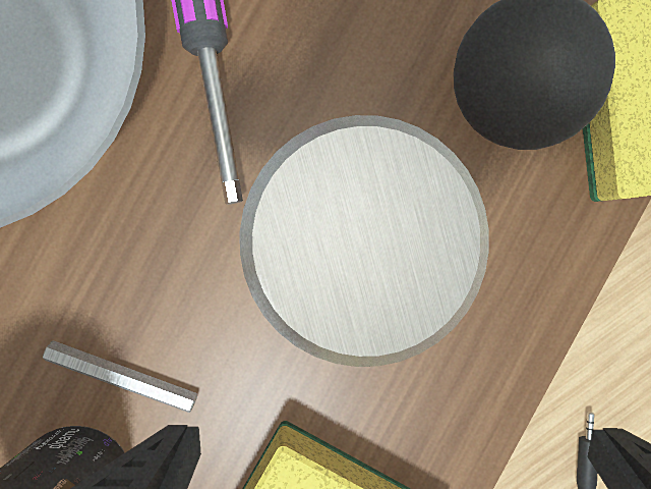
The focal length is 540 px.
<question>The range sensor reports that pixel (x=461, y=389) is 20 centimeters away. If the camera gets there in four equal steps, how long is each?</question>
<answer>That comes to 5 centimeters.</answer>
